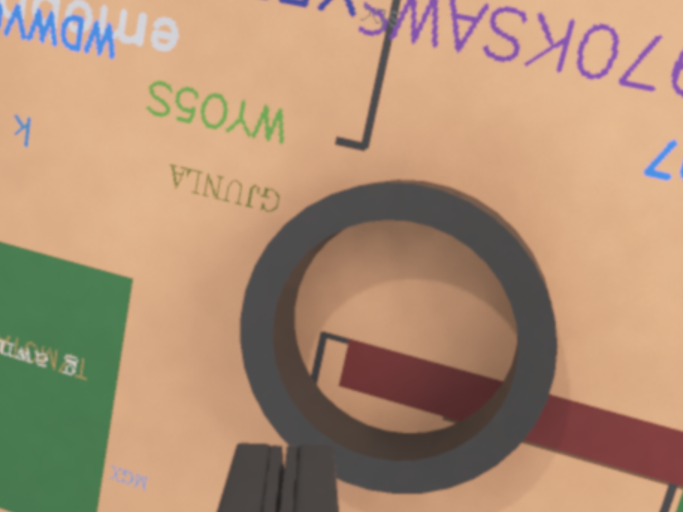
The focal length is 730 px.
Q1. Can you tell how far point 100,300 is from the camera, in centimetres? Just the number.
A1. 27.1

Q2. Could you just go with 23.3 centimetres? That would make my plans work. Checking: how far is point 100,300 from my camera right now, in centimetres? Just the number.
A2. 27.1

